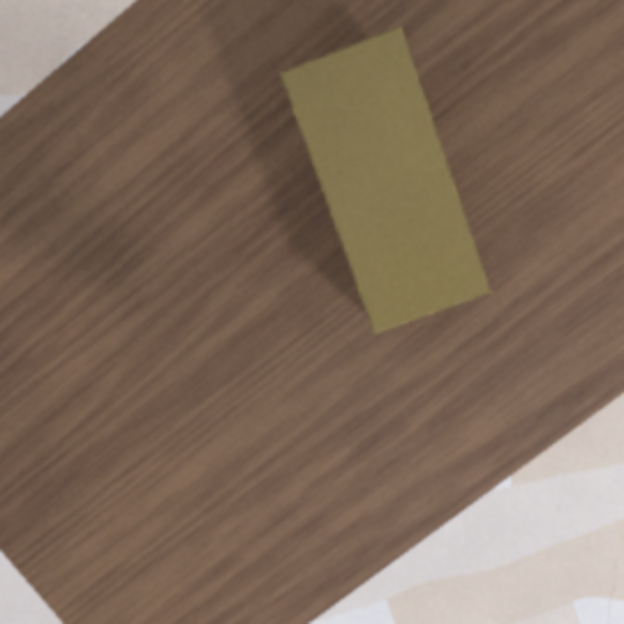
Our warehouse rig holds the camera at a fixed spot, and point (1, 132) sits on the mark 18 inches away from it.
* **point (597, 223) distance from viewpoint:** 16.6 inches.
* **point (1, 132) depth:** 18 inches.
